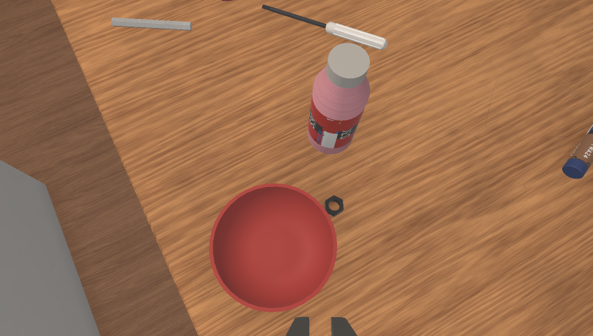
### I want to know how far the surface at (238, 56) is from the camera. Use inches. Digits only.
16.7

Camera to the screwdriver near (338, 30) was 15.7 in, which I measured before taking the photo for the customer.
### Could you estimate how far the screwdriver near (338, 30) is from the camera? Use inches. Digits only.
15.7

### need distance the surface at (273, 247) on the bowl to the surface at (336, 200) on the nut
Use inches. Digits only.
2.7

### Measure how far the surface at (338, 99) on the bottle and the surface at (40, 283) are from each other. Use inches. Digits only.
28.4

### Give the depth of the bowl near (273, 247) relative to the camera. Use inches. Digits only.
13

